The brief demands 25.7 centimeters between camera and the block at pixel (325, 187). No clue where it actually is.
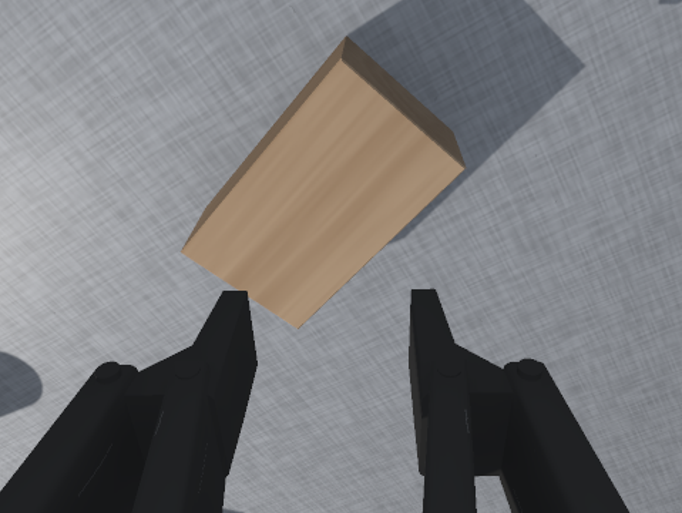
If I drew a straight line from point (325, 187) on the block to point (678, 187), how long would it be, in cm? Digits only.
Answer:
14.7
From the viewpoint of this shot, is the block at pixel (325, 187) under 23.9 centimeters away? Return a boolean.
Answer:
true
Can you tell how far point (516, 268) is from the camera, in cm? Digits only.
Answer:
24.6
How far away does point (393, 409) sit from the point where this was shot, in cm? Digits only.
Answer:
29.6
